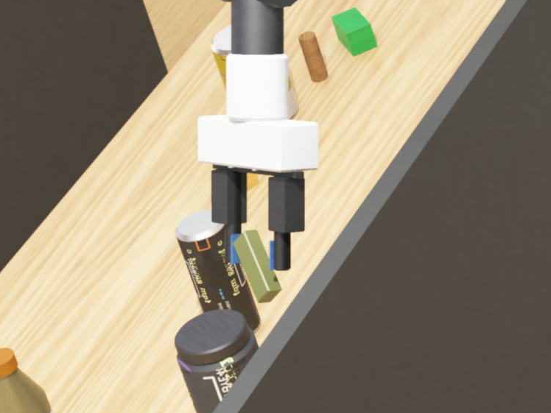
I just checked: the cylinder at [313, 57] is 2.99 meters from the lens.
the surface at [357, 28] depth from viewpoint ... 3.02 meters
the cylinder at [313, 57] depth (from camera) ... 2.99 meters
